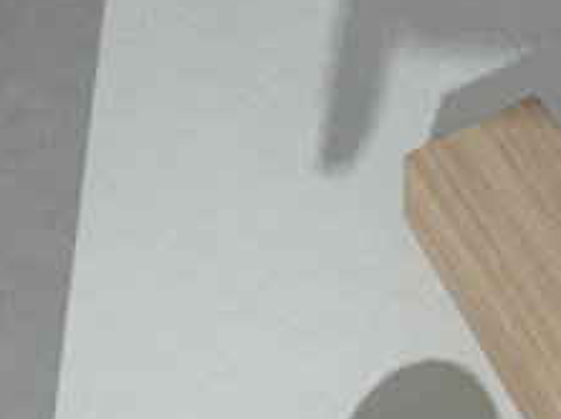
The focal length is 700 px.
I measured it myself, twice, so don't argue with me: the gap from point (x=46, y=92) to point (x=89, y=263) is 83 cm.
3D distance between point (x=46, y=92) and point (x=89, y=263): 83 cm
